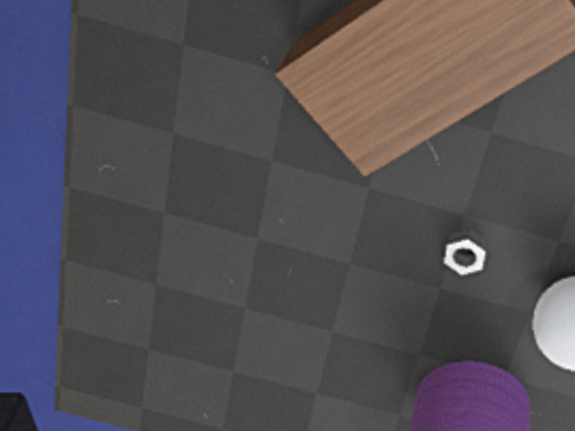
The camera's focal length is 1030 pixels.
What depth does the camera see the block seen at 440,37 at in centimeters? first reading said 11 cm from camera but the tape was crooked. ~35.7 centimetres
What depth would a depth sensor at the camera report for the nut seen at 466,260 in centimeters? ~43.7 centimetres
